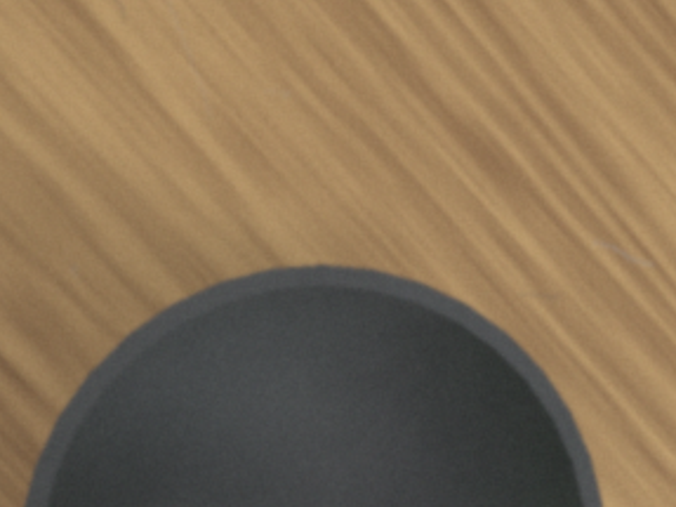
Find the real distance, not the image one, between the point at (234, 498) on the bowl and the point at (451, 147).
Estimated: 0.07 m.
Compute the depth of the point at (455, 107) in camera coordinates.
The depth is 0.173 m.
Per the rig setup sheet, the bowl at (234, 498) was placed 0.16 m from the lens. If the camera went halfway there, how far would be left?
That would be 0.08 m.
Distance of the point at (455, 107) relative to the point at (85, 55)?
Straight line: 0.064 m.
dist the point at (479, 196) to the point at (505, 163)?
Straight line: 0.008 m.
